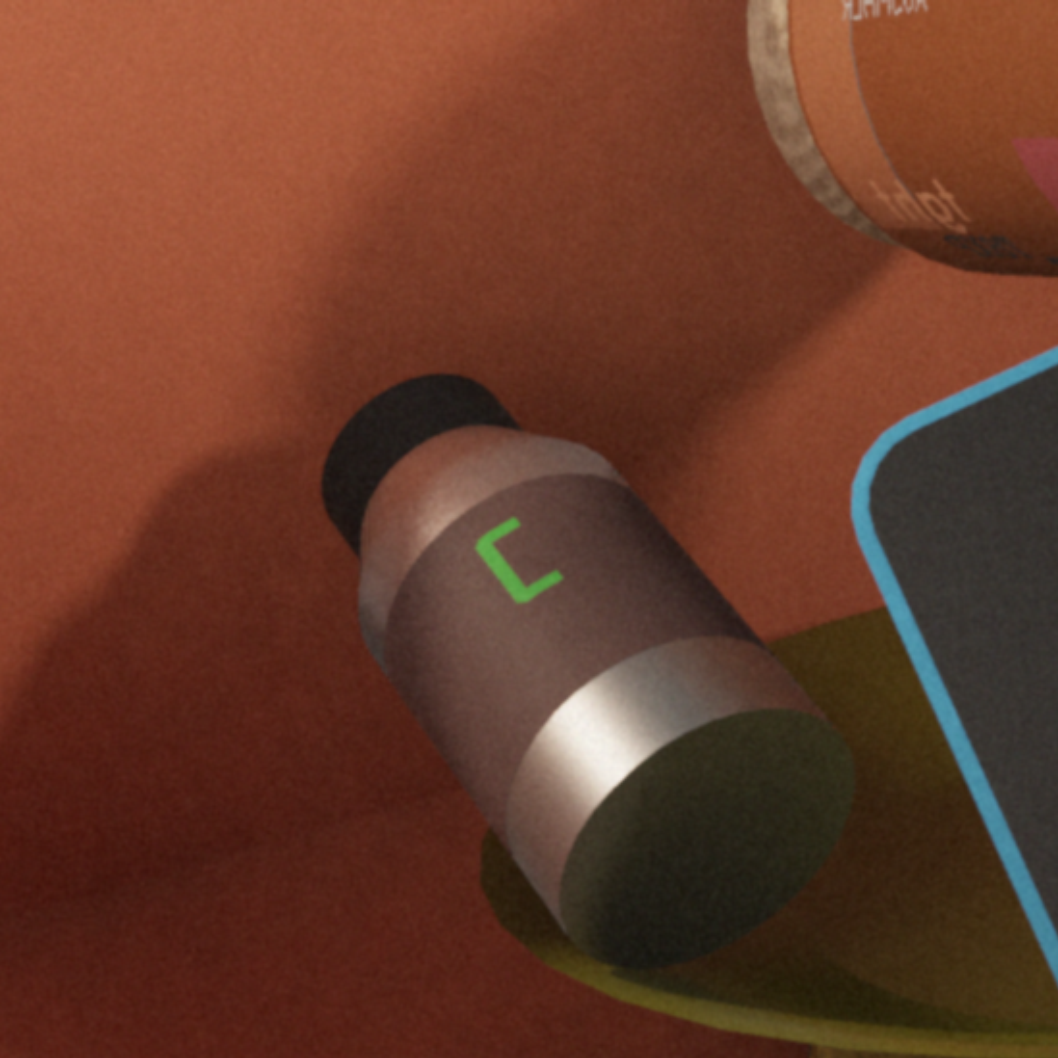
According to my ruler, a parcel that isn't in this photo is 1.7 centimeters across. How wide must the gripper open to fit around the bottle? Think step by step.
Distance from the camera ~ 37.7 cm
Opposite edges: (442, 754), (695, 565)
Size in pixels = sqrt((695 - 442)**2 + (754 - 565)**2) = 316 px
Focal length ~ 2910 px
True size = distance from the camera * size in pixels / focal length = 37.7 * 316 / 2910 = 4.1 cm
